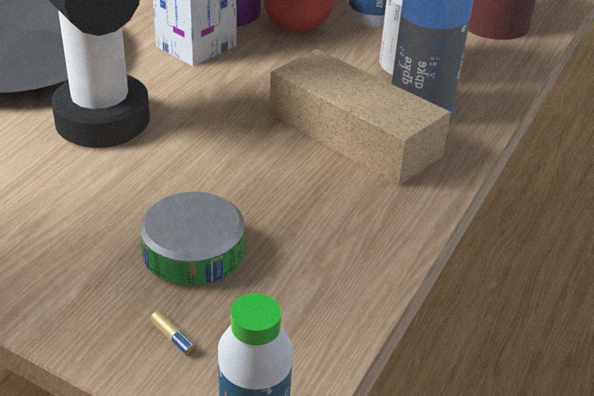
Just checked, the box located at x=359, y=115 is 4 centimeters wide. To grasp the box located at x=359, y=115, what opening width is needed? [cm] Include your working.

Real span ≈ 4.0 cm (your figure)
Answer: 4.0 cm
